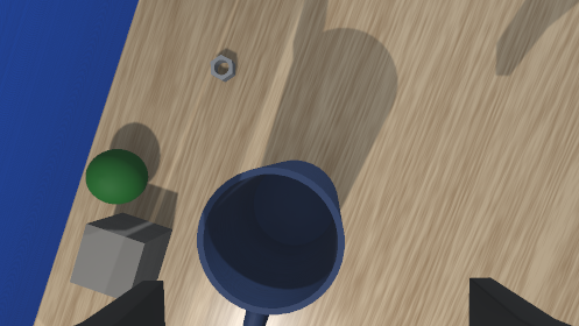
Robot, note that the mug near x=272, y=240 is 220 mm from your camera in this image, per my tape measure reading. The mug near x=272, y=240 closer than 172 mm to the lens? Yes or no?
no
